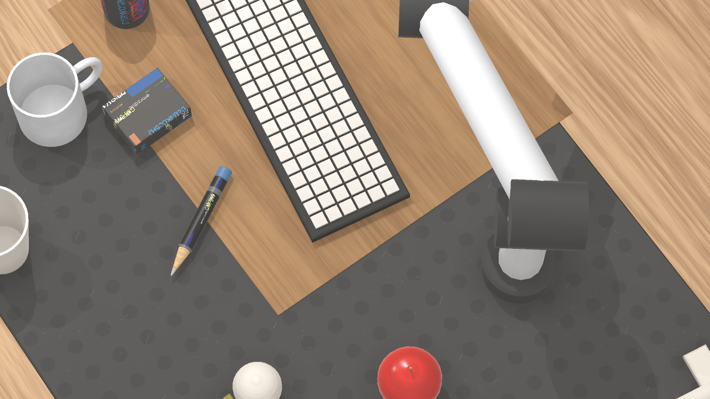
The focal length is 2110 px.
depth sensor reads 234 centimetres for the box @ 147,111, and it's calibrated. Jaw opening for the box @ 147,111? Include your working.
Depth ≈ 234.0 cm (given)
Endpoints: (118, 131), (175, 90)
Size in pixels = √((175 - 118)² + (131 - 90)²) = 70 px
Real size = depth × size in pixels / focal length = 234.0 × 70 / 2110 = 7.8 cm
